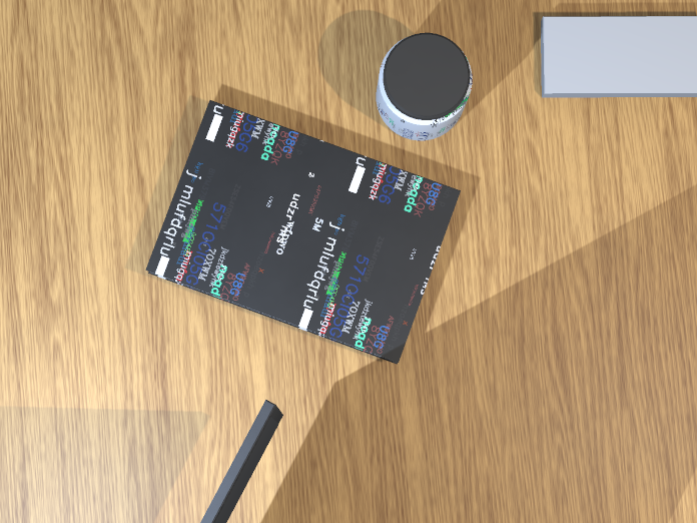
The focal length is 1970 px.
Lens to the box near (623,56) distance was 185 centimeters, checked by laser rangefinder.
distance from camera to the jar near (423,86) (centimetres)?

Around 175 centimeters.

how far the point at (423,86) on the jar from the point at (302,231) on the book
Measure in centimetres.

Around 18 centimeters.

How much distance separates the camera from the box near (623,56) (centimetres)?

185 centimeters.

